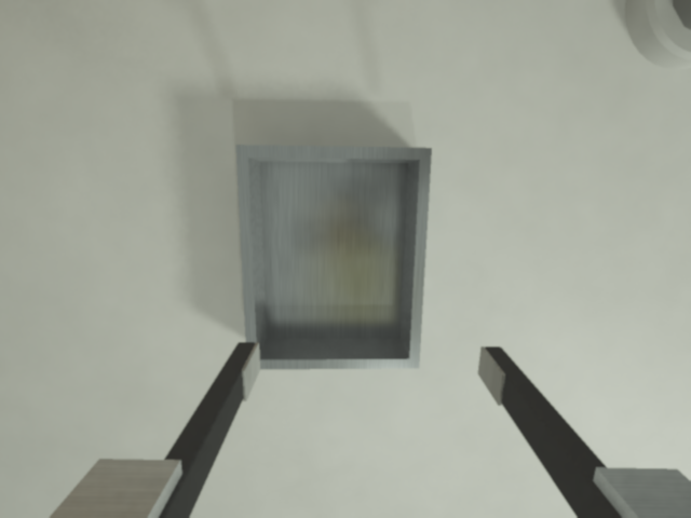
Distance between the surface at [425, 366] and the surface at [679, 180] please 24.4 cm
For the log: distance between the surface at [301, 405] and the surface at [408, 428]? 9.6 cm
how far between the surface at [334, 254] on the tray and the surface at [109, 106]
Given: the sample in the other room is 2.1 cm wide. 19 cm
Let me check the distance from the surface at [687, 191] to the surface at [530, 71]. 15.8 cm
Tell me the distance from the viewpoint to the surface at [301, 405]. 30.1 cm
